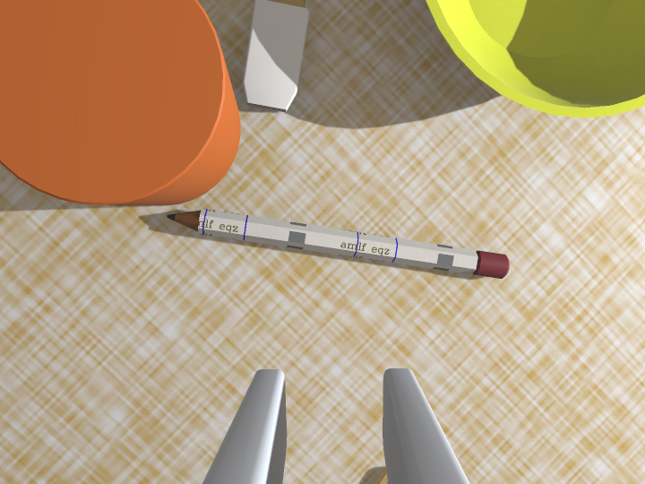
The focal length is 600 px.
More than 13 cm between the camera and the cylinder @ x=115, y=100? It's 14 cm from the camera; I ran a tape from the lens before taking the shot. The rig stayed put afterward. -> yep
